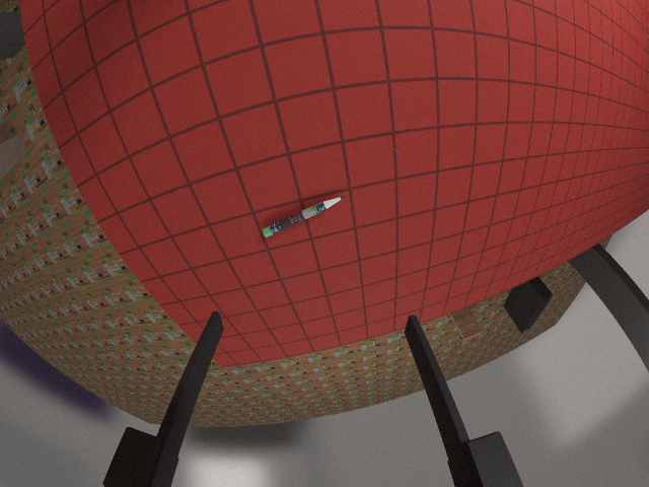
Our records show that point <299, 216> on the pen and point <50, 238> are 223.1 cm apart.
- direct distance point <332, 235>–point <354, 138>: 13.5 cm.
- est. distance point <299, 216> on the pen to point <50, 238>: 223.1 cm.
